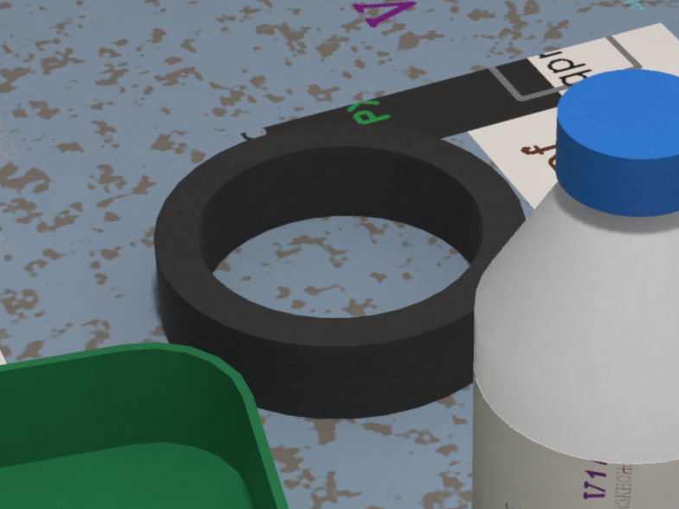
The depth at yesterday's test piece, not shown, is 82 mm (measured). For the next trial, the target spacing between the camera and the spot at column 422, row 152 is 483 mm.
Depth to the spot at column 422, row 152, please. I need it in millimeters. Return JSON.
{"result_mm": 646}

